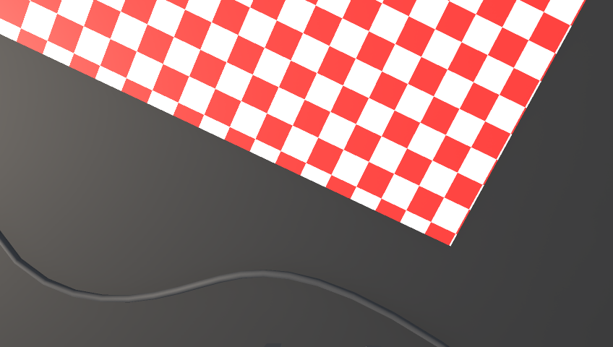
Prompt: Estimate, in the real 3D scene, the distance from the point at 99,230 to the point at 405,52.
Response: Around 18cm, point to point.

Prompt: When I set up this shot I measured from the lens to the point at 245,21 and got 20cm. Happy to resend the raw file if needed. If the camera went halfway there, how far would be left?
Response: That comes to 10cm.

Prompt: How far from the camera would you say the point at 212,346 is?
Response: Depth: 23cm.

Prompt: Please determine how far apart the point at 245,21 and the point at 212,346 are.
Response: I get 17cm.

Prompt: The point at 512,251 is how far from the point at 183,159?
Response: 18cm

